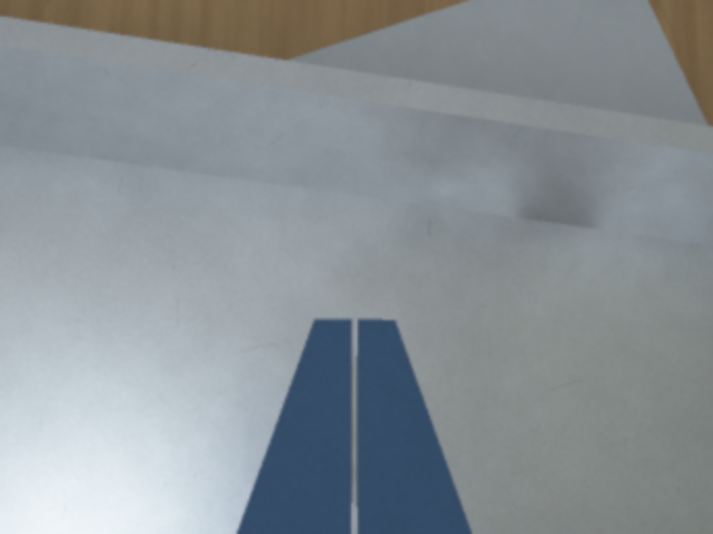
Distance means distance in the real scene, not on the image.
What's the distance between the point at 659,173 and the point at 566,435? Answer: ~0.073 m
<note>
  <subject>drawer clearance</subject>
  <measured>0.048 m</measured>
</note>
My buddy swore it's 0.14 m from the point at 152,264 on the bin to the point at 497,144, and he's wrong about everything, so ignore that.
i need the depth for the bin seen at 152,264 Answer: ~0.212 m
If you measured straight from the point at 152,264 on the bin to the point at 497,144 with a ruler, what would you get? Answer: ~0.092 m
